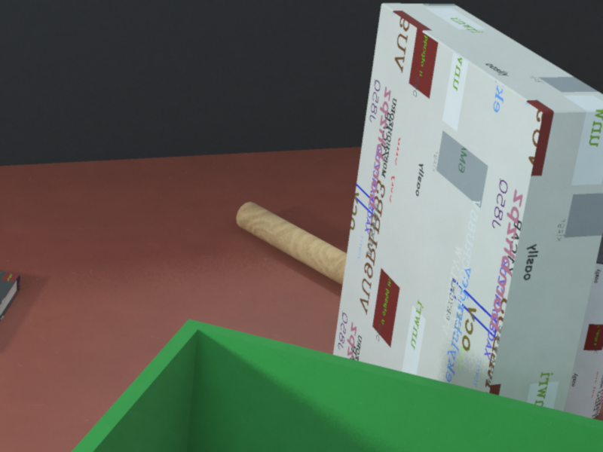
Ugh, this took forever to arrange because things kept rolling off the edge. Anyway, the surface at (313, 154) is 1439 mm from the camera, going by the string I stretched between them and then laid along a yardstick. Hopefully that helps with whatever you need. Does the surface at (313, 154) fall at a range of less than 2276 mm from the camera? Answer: yes
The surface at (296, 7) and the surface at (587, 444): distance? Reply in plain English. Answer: It comes to 800 mm.
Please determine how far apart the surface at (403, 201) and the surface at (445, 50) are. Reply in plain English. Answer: It comes to 107 mm.
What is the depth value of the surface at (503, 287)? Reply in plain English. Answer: 751 mm from the camera.
